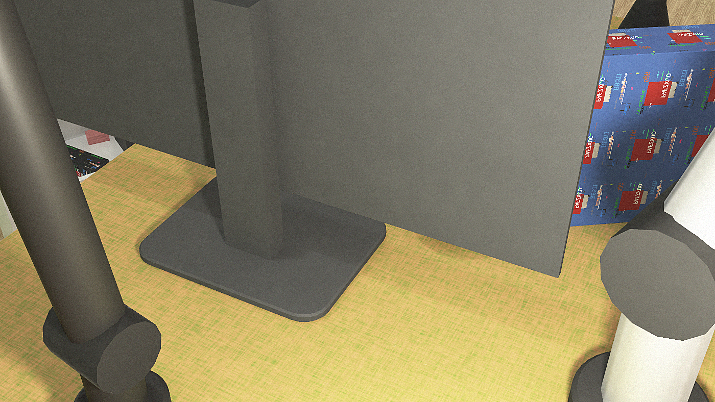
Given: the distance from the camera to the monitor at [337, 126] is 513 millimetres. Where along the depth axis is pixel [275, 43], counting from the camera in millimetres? 500 millimetres.
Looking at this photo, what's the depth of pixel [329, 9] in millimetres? 467 millimetres from the camera.
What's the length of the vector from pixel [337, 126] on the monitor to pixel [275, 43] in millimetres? It comes to 65 millimetres.
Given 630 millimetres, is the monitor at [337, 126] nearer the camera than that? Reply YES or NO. YES
